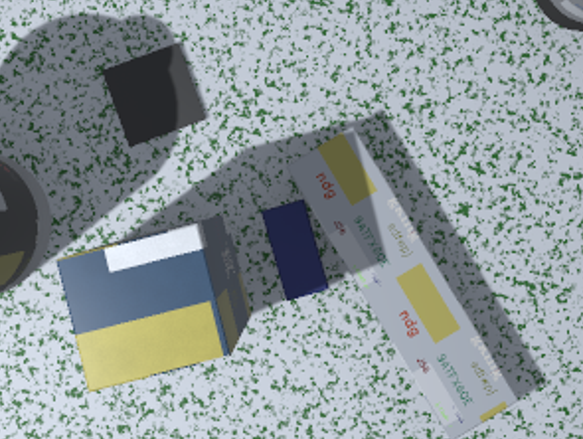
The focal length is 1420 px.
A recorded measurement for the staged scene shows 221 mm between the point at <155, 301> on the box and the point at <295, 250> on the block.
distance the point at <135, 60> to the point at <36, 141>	90 mm.
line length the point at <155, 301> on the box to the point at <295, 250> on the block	221 mm.
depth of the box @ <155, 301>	762 mm.
